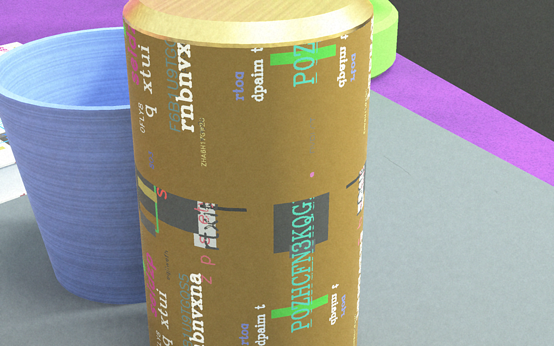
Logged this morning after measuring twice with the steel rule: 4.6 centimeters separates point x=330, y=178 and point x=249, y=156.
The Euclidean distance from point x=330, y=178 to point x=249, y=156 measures 4.6 centimeters.
